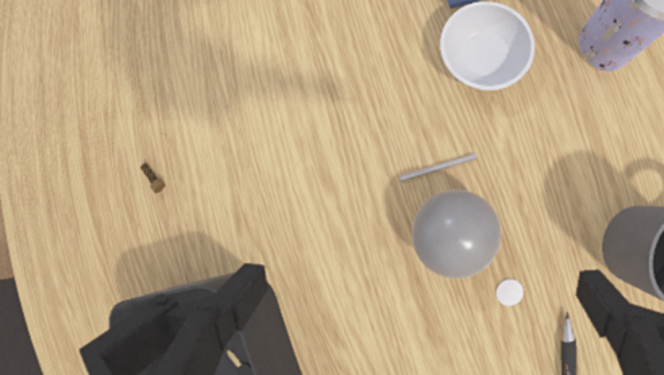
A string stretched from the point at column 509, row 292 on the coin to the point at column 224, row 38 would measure 0.378 meters.
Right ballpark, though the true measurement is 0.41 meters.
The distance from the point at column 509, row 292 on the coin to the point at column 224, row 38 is 0.41 meters.
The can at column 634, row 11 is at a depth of 0.234 meters.
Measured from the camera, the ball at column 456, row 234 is 0.322 meters away.
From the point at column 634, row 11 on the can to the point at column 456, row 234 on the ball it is 0.217 meters.
